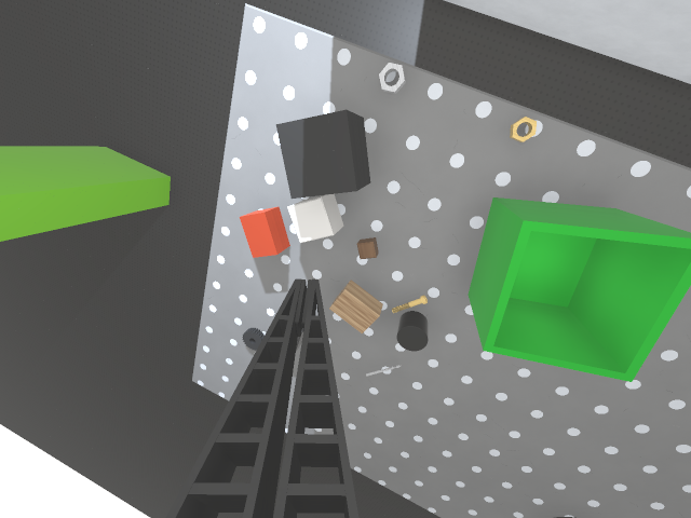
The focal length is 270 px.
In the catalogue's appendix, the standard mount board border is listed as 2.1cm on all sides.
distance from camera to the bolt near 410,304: 30.1cm.
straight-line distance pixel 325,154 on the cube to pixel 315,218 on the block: 6.4cm.
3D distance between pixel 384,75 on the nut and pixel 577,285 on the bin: 25.4cm.
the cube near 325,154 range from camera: 21.6cm.
